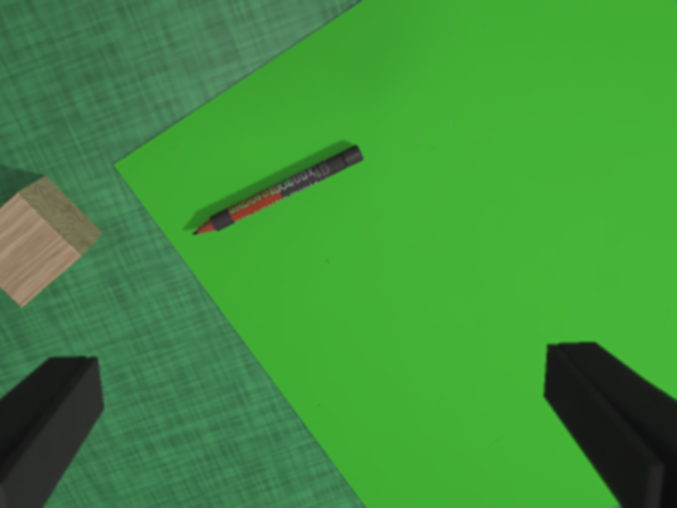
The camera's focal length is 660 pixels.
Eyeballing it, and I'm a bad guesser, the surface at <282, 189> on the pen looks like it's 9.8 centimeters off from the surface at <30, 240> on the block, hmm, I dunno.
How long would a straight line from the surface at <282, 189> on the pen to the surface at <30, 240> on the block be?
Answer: About 14.8 centimeters
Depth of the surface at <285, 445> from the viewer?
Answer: About 47.9 centimeters
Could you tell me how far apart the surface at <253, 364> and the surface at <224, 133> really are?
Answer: About 15.9 centimeters
